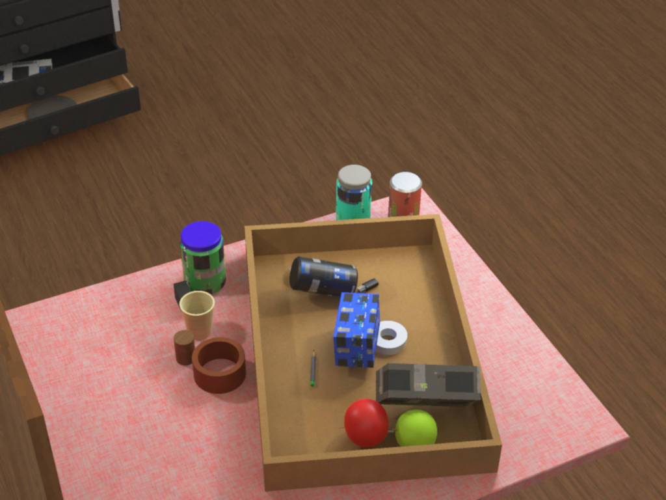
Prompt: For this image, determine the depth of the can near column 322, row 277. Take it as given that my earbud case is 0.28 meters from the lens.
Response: 2.25 meters

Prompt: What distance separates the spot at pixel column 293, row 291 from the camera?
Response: 2.33 meters

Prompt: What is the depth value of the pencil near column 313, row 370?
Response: 2.16 meters

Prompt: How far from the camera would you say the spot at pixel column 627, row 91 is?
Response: 4.29 meters

